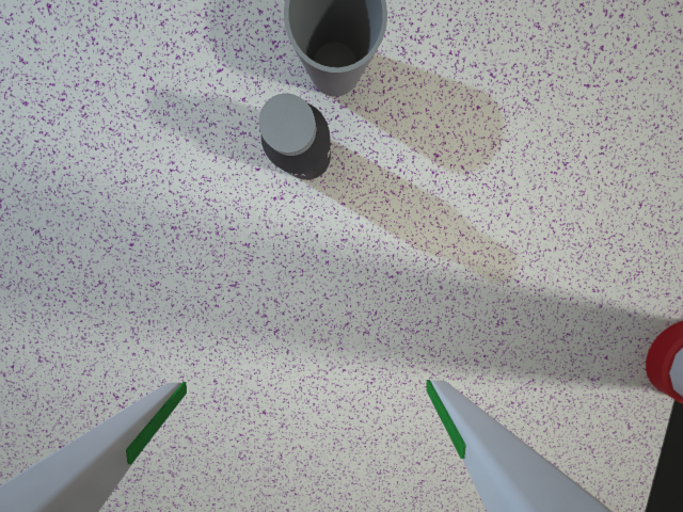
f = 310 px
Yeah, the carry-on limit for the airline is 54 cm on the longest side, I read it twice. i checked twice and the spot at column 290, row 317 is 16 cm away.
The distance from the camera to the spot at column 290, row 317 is 16 cm.
